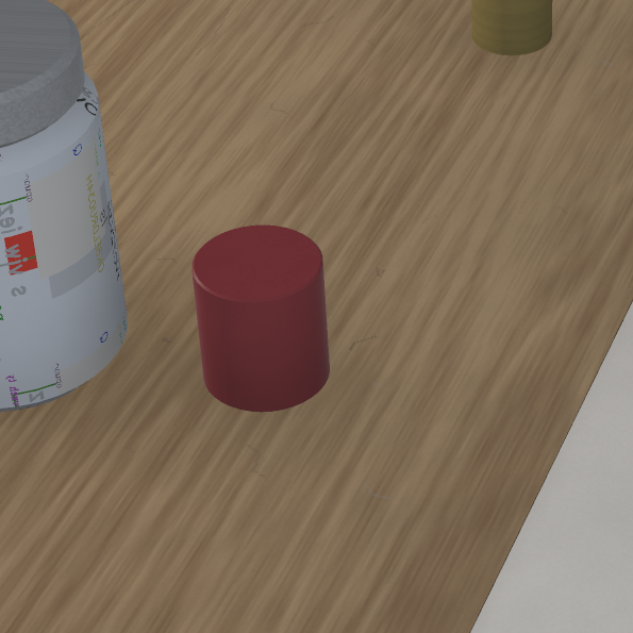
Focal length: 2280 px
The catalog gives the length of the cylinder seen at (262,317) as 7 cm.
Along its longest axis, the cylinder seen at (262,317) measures 7 cm.
